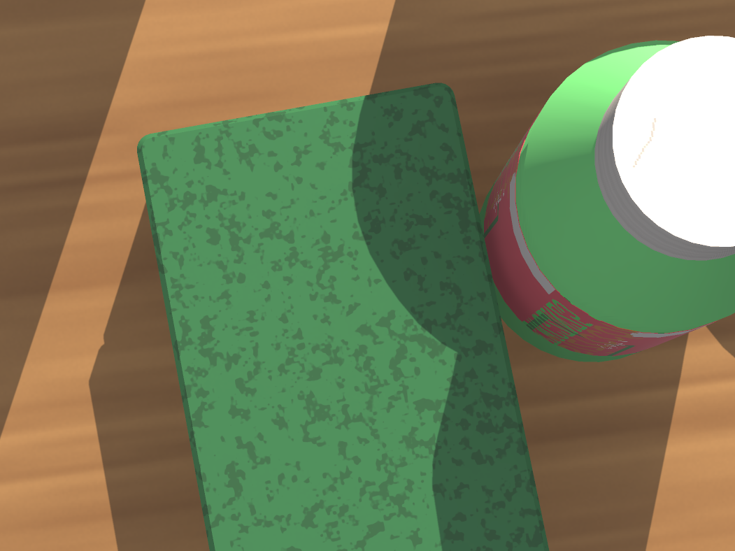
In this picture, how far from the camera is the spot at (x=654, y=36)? 0.323 m
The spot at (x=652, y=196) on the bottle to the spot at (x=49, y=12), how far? 0.148 m
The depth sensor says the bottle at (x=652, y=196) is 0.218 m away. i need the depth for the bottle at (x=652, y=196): 0.218 m
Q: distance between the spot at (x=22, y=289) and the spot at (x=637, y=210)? 0.138 m
